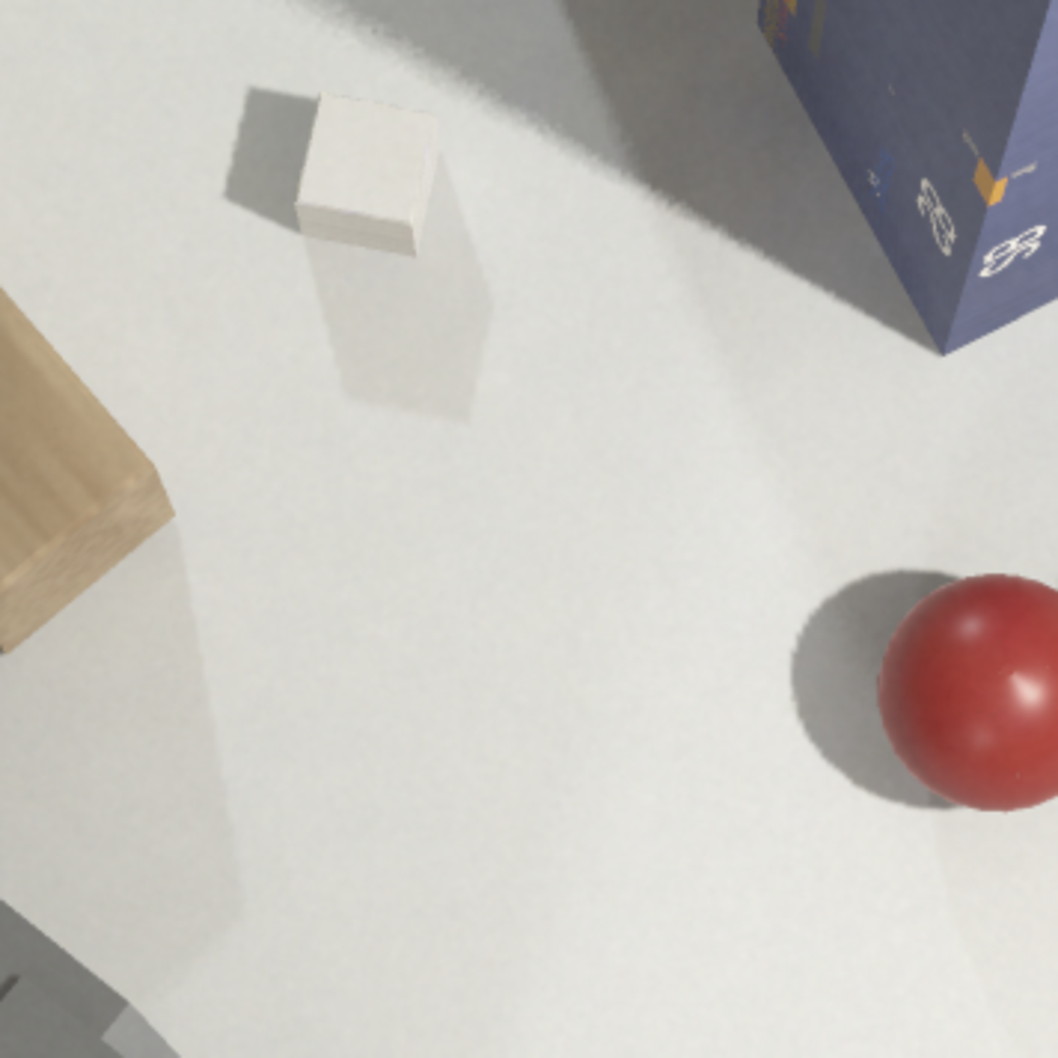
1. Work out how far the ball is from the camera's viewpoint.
Along the camera's viewing axis, the ball is 77 centimetres out.
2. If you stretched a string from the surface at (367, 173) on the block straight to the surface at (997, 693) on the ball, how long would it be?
The distance from the surface at (367, 173) on the block to the surface at (997, 693) on the ball is 15.3 centimetres.
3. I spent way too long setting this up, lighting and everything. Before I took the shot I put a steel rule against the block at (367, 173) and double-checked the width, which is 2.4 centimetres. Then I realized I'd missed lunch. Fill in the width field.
Width-wise, the block at (367, 173) comes in at 2.4 centimetres.
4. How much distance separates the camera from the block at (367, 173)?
The camera depth at the block at (367, 173) is 82.3 centimetres.
